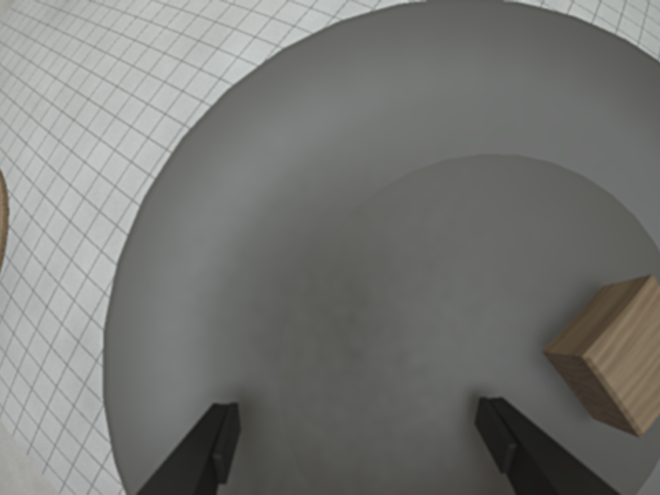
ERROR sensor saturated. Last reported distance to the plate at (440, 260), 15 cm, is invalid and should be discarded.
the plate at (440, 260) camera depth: 11.9 cm
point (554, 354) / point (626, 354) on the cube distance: 2.2 cm
